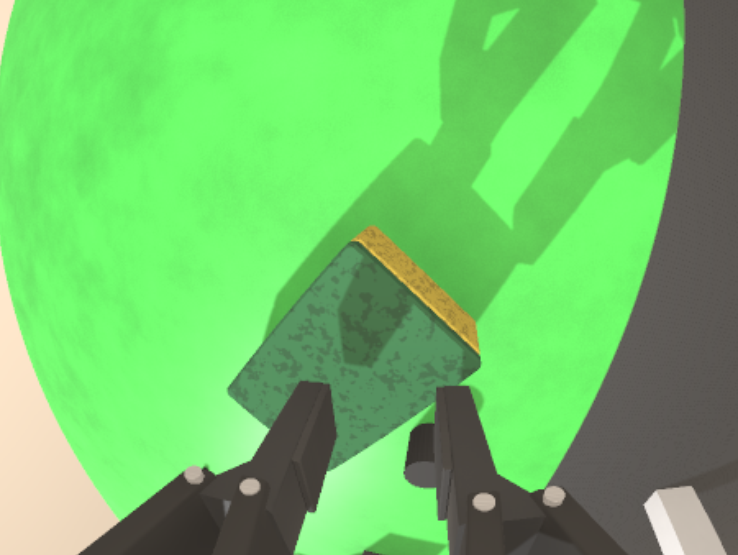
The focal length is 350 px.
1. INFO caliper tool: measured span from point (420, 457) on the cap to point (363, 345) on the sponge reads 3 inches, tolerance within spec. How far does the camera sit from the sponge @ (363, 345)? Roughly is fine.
5 inches
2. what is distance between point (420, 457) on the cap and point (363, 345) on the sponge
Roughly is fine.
3 inches
